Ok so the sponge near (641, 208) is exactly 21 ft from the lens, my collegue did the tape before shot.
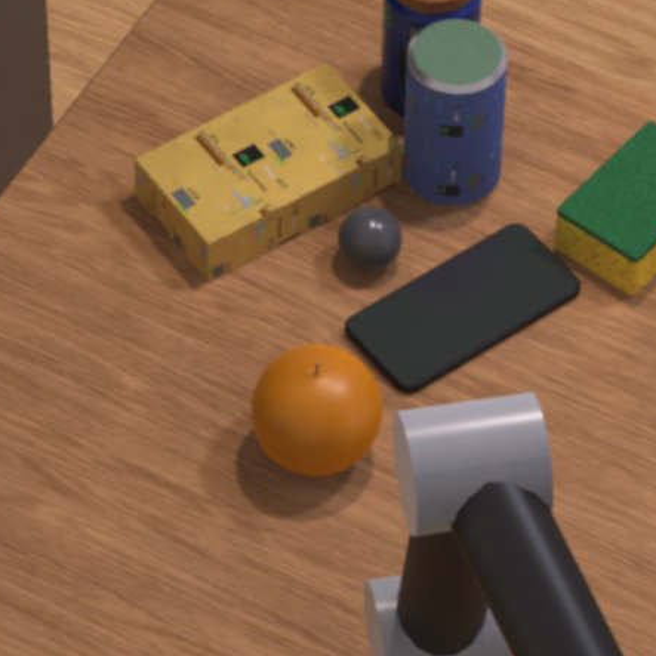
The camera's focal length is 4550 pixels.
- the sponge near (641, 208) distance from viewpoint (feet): 21
